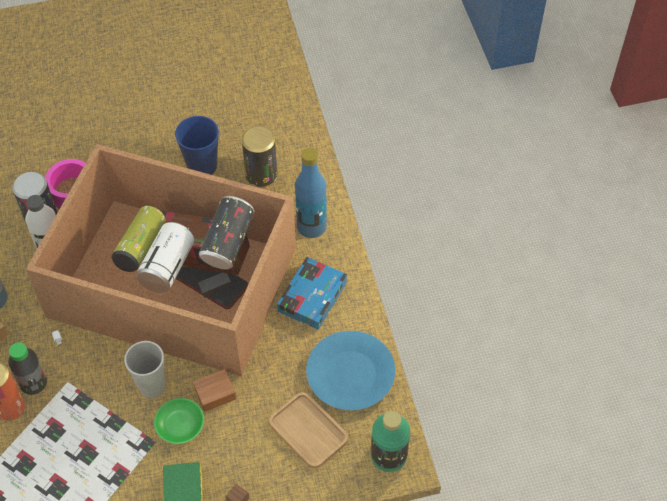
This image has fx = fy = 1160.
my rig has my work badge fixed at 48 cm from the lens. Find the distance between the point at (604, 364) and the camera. That's 322 cm.
